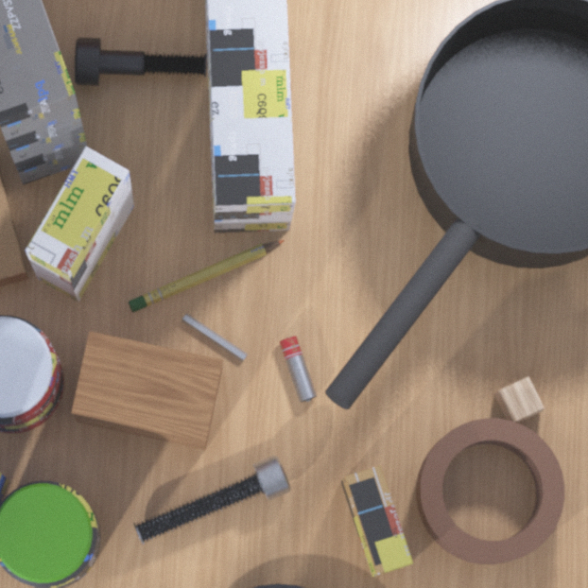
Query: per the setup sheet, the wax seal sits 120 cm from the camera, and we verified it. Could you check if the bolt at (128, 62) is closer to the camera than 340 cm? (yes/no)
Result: Yes
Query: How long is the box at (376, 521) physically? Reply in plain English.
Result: Along its longest axis, the box at (376, 521) measures 8 cm.
